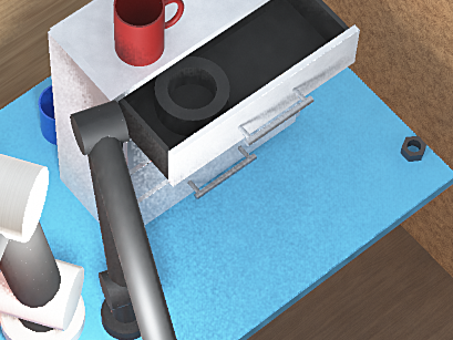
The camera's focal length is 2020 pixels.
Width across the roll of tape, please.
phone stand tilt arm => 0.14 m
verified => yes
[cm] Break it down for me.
Depth ≈ 310.7 cm
Opposite edges: (158, 115), (223, 72)
Size in the image = sqrt((223 - 158)^2 + (115 - 72)^2) = 78 px
Real size = depth * size in the image / focal length = 310.7 * 78 / 2020 = 12.0 cm
